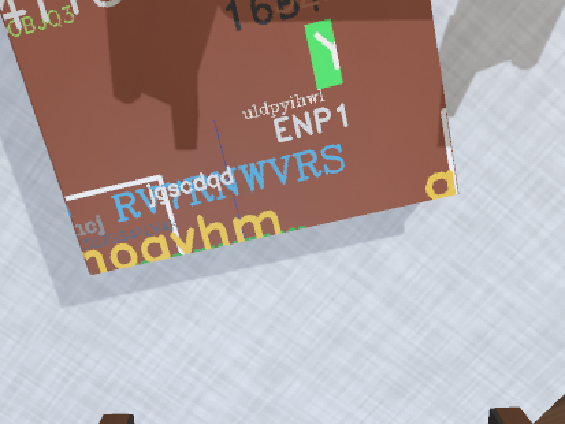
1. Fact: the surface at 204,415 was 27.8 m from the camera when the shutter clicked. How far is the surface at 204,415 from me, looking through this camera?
I think there's been a mix-up: it looks like 27.8 centimetres, not 27.8 m.
